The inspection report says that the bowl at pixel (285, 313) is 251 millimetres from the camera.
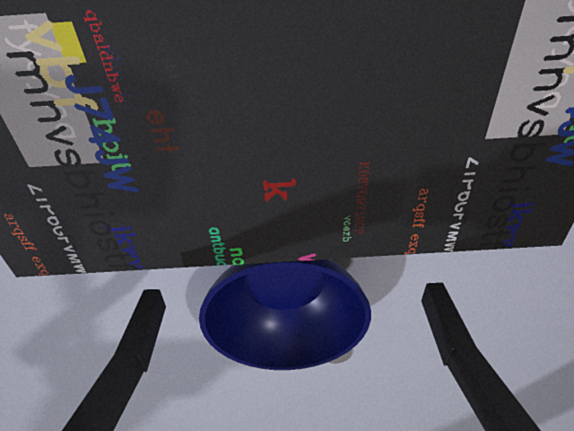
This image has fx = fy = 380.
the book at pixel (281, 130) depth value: 136 millimetres
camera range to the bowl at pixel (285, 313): 251 millimetres
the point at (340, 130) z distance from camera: 137 millimetres
